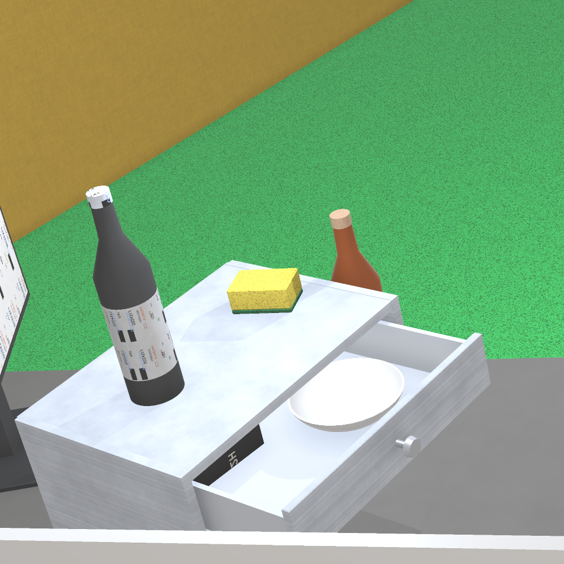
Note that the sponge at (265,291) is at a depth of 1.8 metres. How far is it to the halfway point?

Going by the figure you gave, it's 0.9 metres.

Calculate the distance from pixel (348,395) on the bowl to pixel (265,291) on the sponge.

0.16 metres

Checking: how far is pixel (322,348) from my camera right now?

1.72 metres.

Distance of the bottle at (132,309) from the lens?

That's 1.63 metres.

